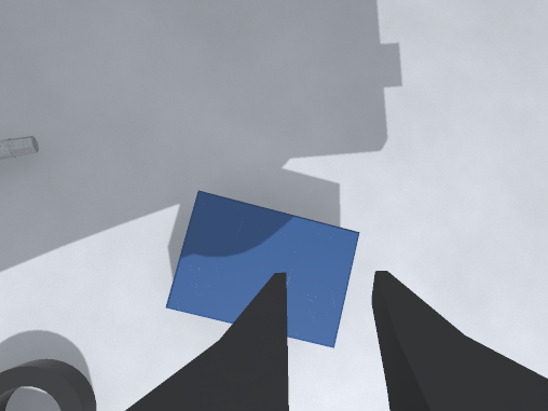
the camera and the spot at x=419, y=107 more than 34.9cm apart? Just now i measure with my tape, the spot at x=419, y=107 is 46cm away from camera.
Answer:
yes
